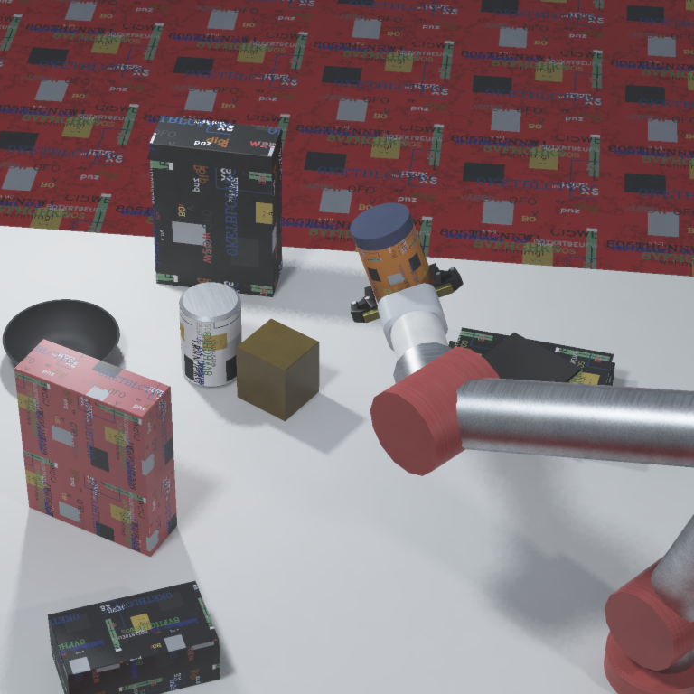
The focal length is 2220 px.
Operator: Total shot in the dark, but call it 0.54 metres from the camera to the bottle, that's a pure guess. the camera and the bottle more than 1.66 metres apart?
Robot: Yes.
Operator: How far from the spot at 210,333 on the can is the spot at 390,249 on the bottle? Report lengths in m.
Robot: 0.37
